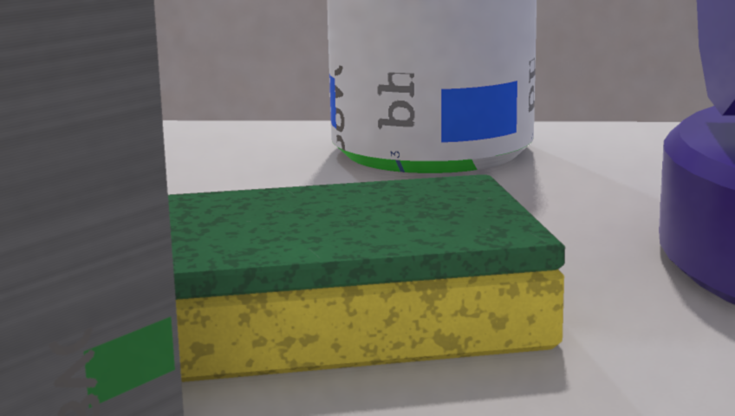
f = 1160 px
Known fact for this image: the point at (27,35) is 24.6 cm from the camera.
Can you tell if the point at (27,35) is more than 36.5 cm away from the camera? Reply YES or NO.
NO.
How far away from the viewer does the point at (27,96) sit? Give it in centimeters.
24.8 cm.
